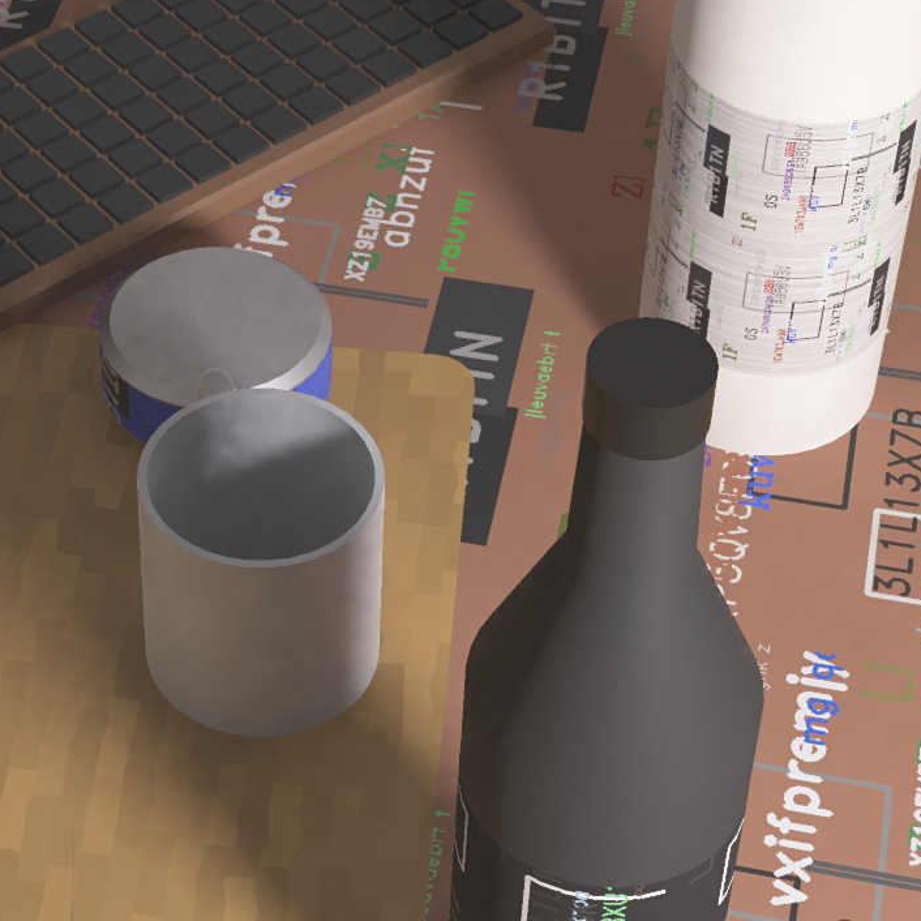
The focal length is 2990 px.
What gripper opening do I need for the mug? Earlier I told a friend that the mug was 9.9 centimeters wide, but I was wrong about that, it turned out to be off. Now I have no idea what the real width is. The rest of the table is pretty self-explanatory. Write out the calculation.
Depth ≈ 96.1 cm
Edge pixels: (141, 549), (381, 557)
Size in pixels = √((381 - 141)² + (557 - 549)²) = 240 px
Physical size = depth × size in pixels / focal length = 96.1 × 240 / 2990 = 7.7 cm
